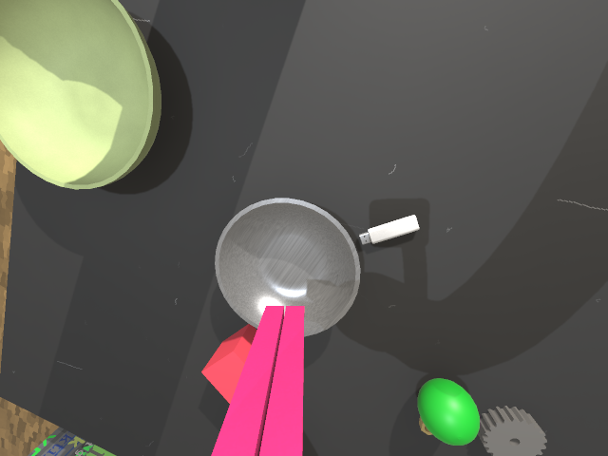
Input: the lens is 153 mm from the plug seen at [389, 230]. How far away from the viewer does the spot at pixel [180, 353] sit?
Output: 206 mm.
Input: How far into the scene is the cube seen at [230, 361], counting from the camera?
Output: 161 mm.
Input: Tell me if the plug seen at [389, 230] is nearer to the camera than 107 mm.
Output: No.
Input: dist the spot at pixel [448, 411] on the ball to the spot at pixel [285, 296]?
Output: 120 mm.
